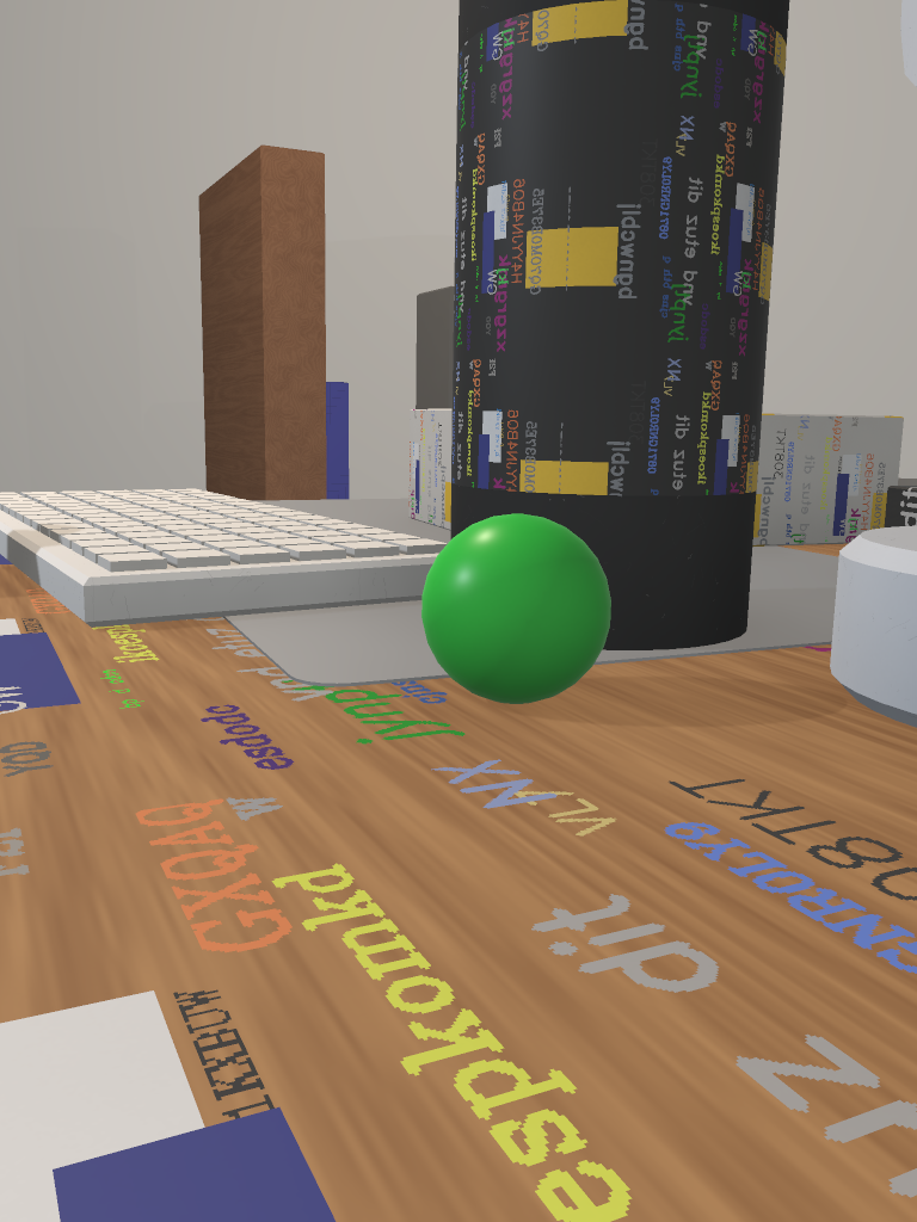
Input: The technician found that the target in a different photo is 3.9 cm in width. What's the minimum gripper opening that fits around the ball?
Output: 3.8 cm
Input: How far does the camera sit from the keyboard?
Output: 30.3 cm
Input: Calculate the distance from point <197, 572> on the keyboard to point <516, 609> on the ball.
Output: 13.3 cm
